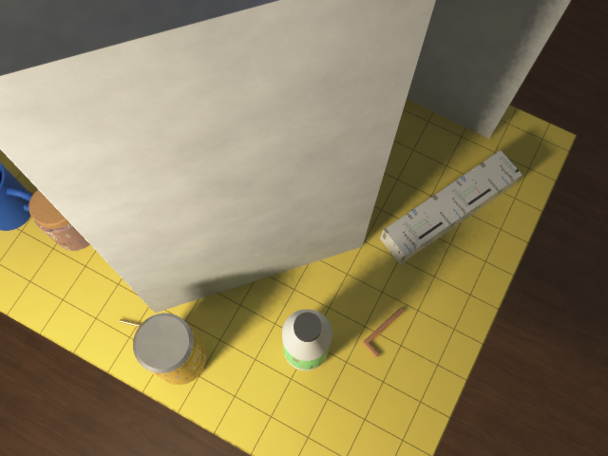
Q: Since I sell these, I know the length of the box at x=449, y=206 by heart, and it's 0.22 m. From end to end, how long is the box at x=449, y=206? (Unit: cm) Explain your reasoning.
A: Physical size ≈ 22.0 cm (your figure)
No estimate is needed, so the answer is 22.0 cm.
